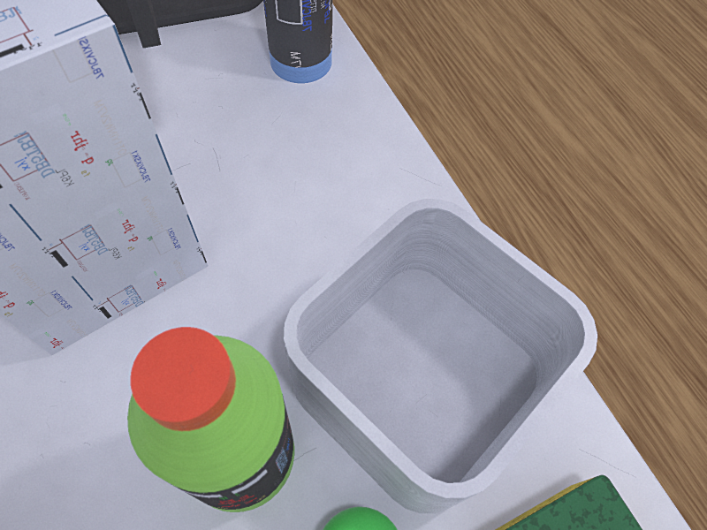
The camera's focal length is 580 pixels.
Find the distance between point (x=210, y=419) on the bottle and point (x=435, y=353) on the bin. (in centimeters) About 17.1 centimetres
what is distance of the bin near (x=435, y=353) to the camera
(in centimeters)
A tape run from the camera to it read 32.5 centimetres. 32.5 centimetres
